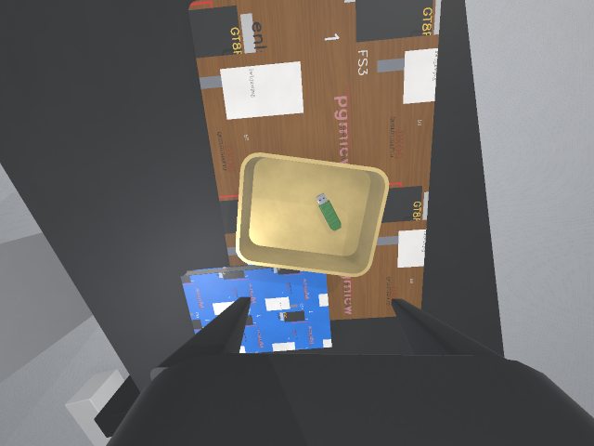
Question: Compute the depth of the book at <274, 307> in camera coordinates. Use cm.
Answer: 33.8 cm

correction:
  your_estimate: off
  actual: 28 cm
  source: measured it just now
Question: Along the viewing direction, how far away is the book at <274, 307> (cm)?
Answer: 28 cm

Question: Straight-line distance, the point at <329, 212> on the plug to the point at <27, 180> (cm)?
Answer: 34.6 cm

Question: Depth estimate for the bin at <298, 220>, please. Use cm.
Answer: 26.5 cm

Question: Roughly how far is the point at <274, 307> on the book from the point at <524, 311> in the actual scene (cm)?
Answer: 152.8 cm

